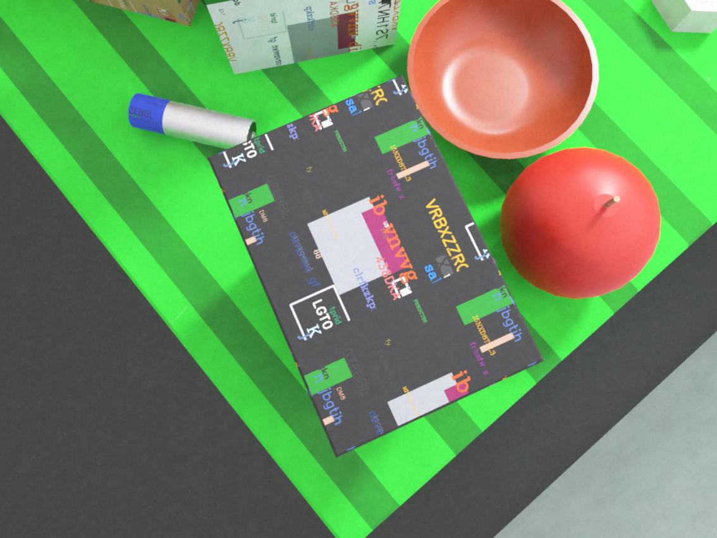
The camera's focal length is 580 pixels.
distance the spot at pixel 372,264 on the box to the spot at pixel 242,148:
5.1 cm
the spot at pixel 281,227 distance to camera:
16.7 cm
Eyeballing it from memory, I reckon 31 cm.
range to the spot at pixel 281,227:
16.7 cm
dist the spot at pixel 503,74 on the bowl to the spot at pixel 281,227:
21.1 cm
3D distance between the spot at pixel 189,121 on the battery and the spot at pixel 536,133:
18.3 cm
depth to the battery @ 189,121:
30.4 cm
